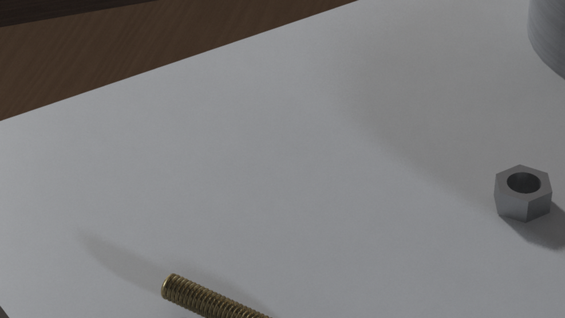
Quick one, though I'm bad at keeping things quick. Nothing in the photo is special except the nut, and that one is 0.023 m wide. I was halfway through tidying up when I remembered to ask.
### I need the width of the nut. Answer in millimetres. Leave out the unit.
23

